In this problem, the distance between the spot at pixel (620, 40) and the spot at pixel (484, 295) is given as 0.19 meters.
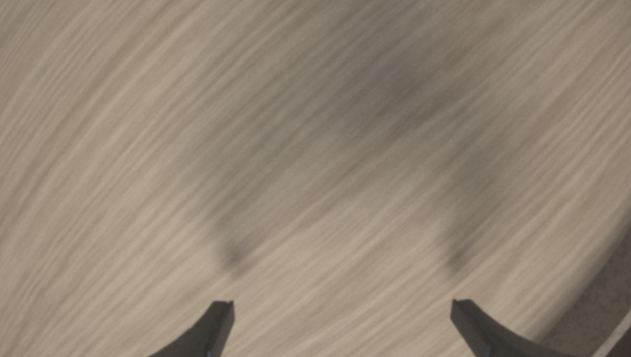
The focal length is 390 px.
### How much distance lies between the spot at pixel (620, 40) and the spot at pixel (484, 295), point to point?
0.19 meters.

